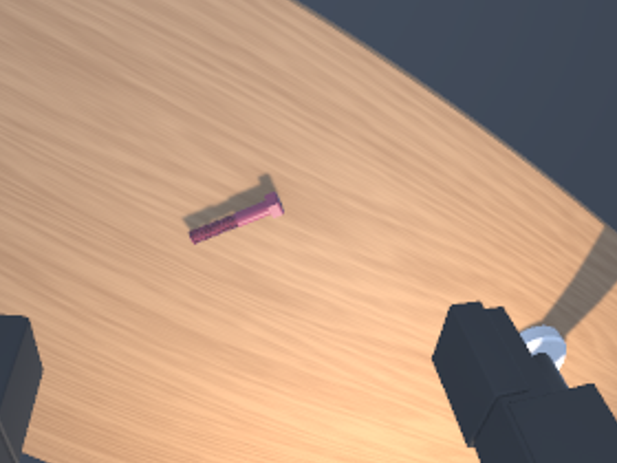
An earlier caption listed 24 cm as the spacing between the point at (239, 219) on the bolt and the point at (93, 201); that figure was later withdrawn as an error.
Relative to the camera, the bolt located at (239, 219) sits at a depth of 41.9 cm.
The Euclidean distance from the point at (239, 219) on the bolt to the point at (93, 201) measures 11.5 cm.
